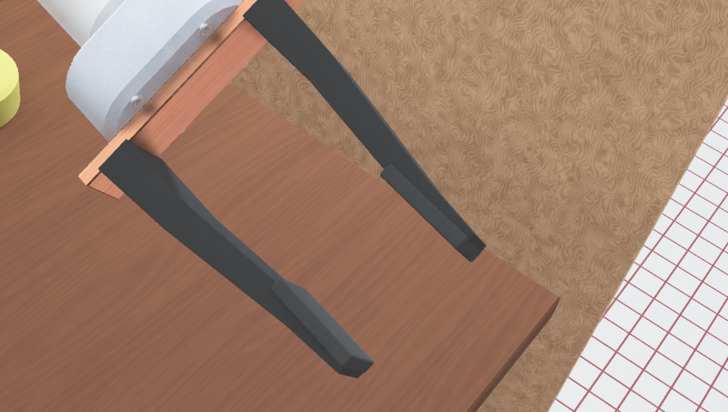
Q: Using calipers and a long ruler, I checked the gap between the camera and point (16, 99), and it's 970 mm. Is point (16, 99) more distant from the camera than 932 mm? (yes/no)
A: Yes.
